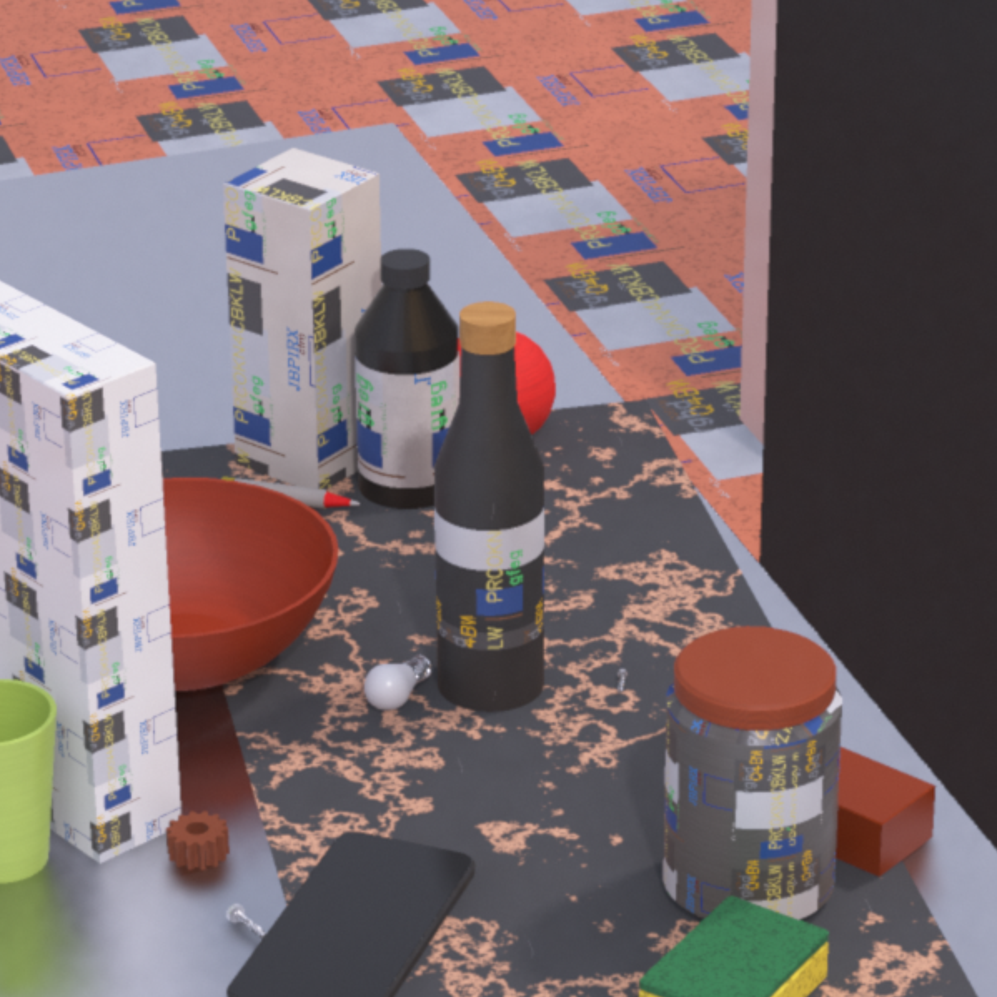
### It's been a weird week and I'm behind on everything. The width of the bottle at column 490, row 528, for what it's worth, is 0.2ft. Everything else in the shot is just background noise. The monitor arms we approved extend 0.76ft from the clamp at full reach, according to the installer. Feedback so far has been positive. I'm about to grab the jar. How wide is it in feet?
0.3ft.

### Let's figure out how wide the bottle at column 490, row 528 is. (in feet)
0.2ft.

